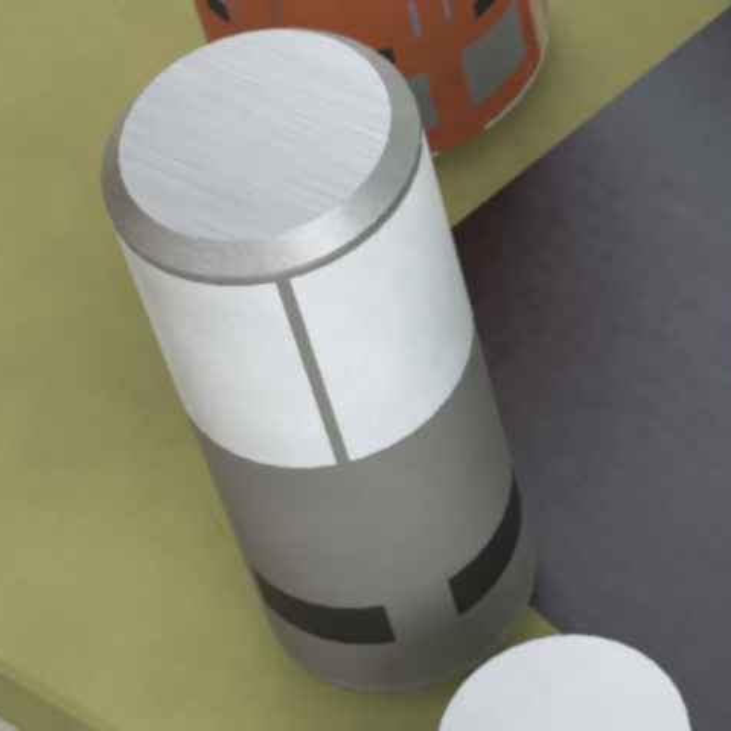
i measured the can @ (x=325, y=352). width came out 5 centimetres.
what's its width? 5 centimetres
